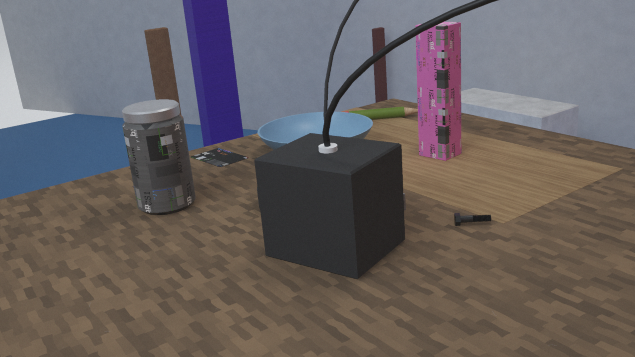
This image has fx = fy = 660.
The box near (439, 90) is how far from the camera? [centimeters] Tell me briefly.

The box near (439, 90) is at a depth of 89.2 centimetres.

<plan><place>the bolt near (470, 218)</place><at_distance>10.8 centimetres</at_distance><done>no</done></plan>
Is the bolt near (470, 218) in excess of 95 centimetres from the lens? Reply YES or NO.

NO.

